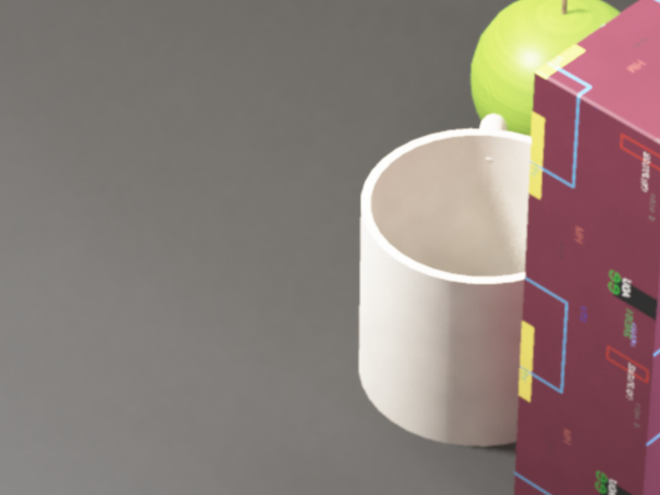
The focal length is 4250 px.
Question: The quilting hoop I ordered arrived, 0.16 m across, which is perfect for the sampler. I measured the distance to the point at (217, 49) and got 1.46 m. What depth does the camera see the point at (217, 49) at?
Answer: 1.46 m

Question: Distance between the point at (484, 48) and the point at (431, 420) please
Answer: 0.15 m

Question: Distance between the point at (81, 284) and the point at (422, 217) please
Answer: 0.11 m

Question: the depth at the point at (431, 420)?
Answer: 1.31 m

